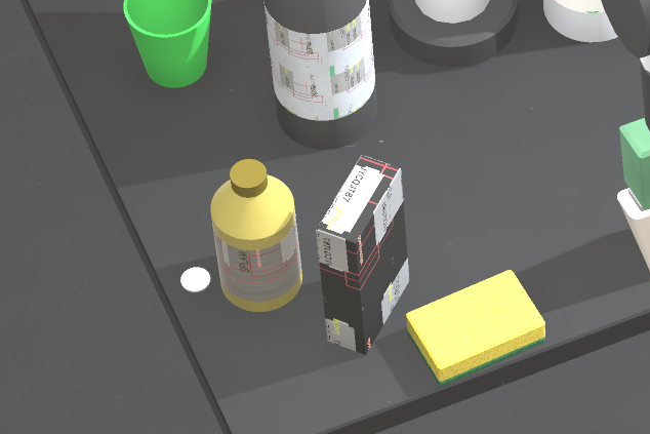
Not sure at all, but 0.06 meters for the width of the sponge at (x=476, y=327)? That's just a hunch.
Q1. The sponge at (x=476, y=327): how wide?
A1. 0.07 meters

